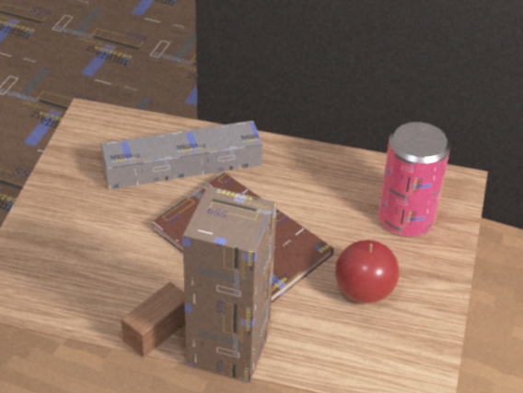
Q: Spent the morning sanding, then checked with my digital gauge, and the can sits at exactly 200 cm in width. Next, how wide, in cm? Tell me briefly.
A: It looks closer to 6.4 cm, so I'd double-check that 200 cm.
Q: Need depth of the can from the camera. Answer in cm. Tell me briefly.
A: Looks like 119 cm.
